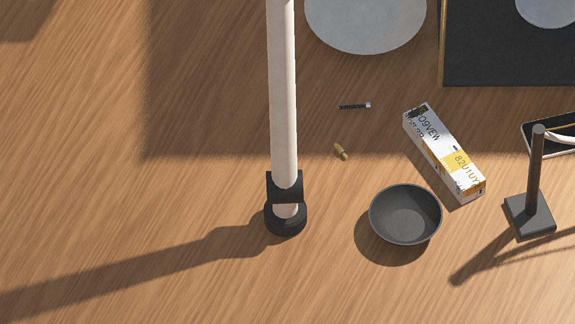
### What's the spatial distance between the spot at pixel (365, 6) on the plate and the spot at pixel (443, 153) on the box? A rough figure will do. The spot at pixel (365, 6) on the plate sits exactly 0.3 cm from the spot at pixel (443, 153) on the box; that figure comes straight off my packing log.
0.3 cm can't be right. It looks like about 0.3 m.

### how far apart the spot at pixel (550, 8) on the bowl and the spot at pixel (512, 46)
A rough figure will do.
0.1 m

